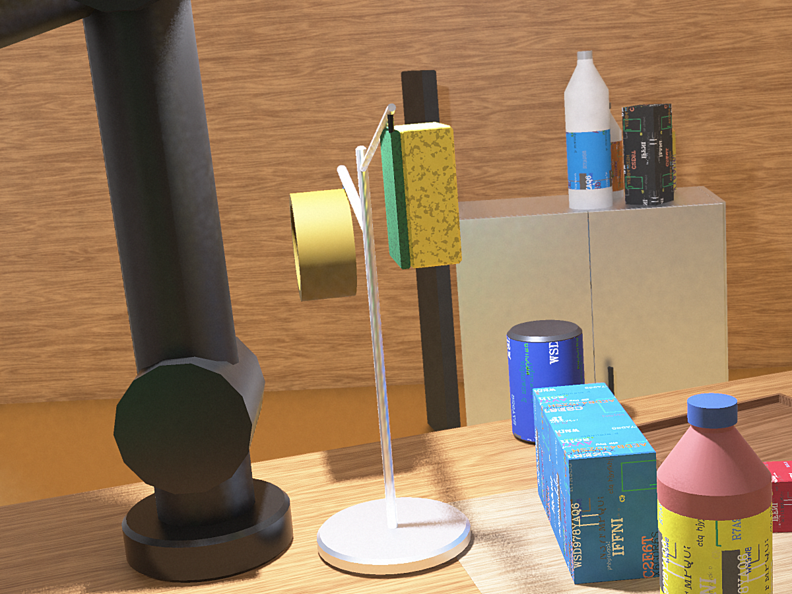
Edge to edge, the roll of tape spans 5.2 centimeters.
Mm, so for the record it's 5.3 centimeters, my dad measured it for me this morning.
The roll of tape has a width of 5.3 centimeters.
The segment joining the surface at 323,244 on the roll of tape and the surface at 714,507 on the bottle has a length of 41.7 centimeters.
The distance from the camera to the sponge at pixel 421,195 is 70.2 centimeters.
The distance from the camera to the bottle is 69 centimeters.
